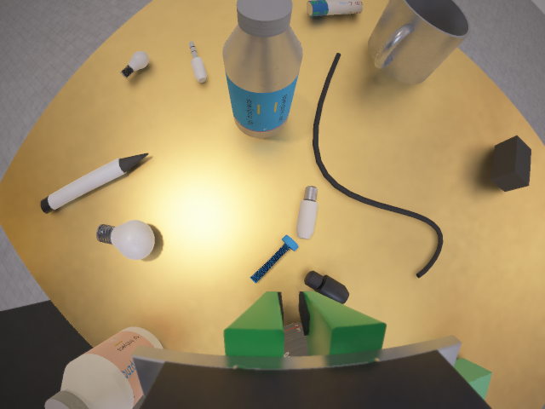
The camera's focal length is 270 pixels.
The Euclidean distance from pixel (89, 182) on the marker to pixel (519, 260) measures 51.2 centimetres.
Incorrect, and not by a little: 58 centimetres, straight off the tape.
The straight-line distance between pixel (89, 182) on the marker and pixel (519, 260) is 58 centimetres.
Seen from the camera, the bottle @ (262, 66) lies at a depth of 16.3 centimetres.
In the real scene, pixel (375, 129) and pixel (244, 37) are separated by 19.7 centimetres, point to point.
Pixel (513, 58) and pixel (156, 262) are 296.6 centimetres apart.
